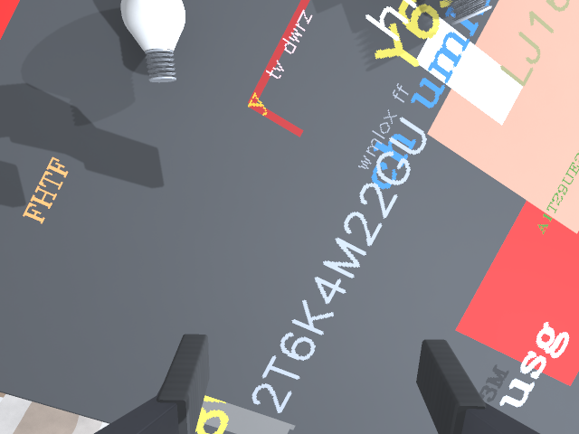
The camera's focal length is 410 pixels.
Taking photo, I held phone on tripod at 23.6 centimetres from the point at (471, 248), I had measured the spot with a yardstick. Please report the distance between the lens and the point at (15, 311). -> 18 centimetres
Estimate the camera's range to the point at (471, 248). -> 23.6 centimetres
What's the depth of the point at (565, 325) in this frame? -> 26.5 centimetres
